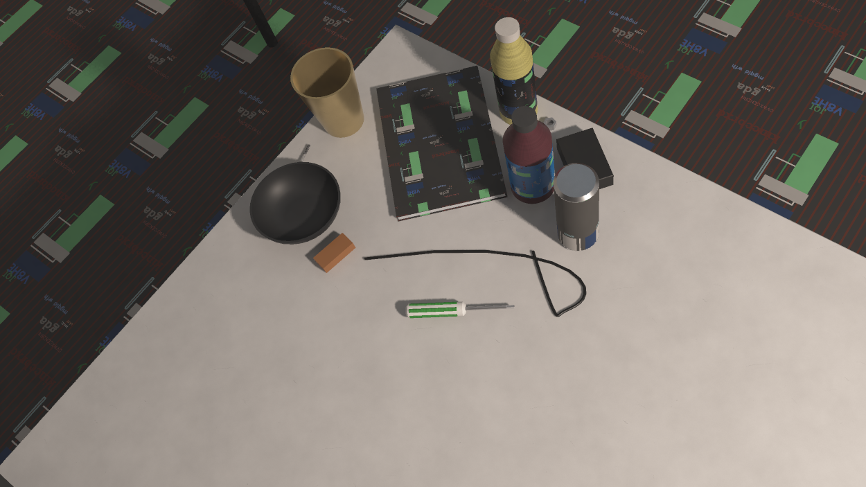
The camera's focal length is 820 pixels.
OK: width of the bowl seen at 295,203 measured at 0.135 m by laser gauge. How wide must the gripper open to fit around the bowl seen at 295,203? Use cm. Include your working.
Actual span = 13.5 cm (from the question)
There's nothing to calculate: the width is 13.5 cm.
